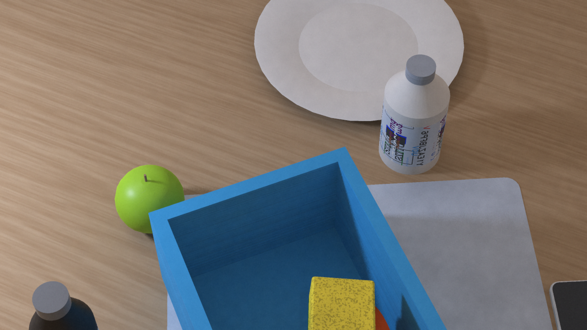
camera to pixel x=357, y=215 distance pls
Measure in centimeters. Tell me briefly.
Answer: About 100.4 cm.
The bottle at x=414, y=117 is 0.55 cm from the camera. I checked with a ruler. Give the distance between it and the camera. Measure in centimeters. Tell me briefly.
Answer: I think there's been a mix-up: it looks like 106.7 cm, not 0.55 cm.
